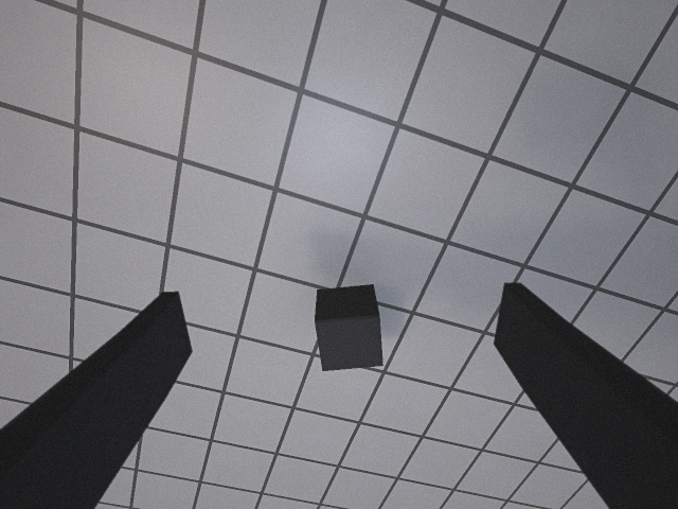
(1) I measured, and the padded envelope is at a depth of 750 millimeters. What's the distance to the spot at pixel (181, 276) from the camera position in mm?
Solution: 193 millimeters.
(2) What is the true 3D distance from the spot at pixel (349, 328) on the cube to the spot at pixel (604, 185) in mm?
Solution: 142 millimeters.
